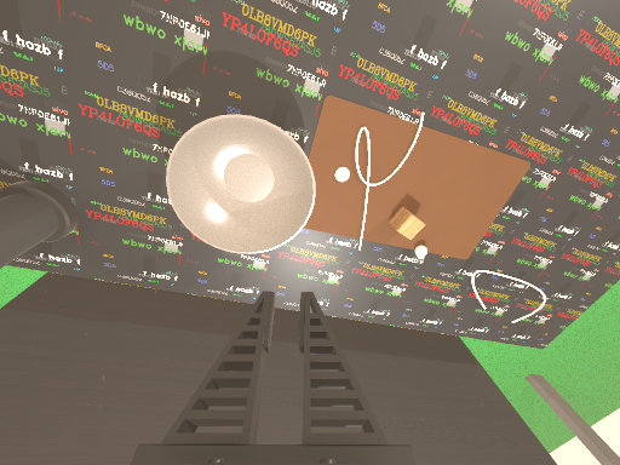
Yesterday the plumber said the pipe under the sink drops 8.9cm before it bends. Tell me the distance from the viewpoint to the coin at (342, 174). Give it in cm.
~39.5 centimeters.

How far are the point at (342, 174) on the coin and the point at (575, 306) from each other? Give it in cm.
~74.5 centimeters.

